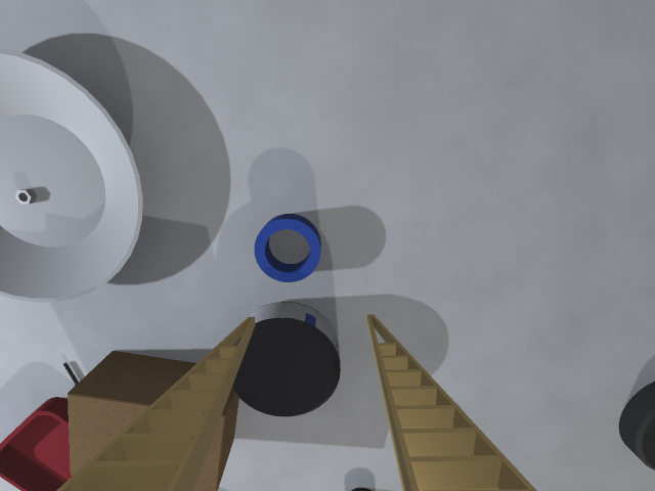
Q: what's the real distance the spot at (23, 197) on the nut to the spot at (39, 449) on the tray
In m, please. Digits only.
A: 0.232
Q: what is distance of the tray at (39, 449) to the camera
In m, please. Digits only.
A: 0.307
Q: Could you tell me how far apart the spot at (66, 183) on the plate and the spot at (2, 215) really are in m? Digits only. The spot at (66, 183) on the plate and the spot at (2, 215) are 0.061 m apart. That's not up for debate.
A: 0.061
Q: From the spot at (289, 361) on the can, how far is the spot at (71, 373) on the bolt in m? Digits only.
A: 0.211
